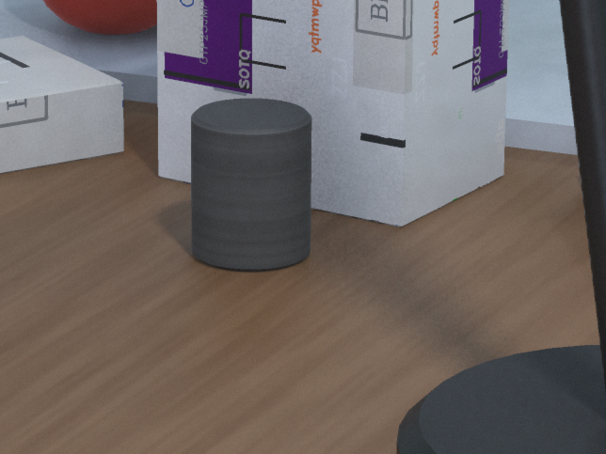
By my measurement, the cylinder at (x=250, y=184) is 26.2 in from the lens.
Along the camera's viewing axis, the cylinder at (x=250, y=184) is 26.2 in out.
